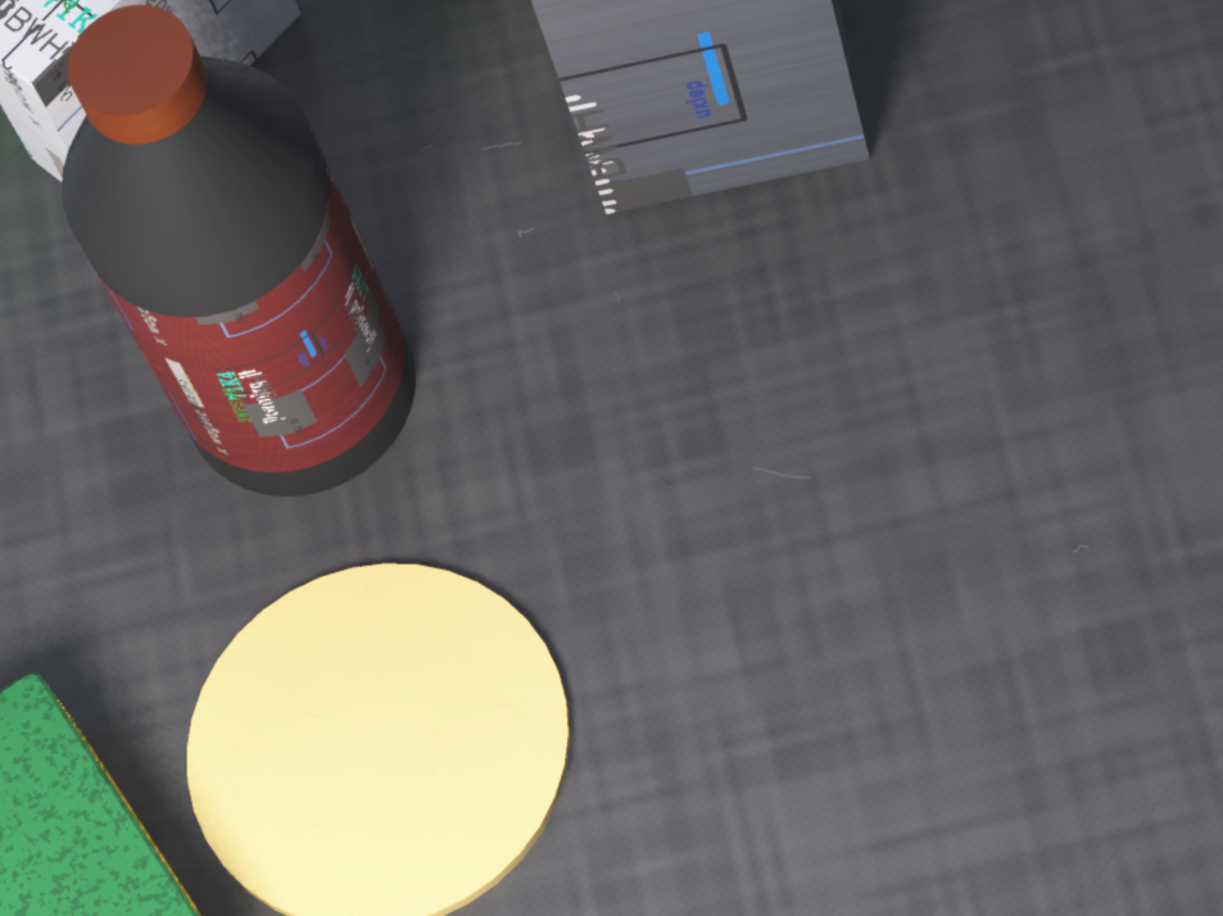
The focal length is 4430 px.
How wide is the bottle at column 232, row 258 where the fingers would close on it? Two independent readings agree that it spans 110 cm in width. About 6.1 cm, going by the photo. Is 110 cm a typo?
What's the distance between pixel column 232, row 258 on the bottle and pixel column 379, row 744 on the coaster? 14.1 cm.
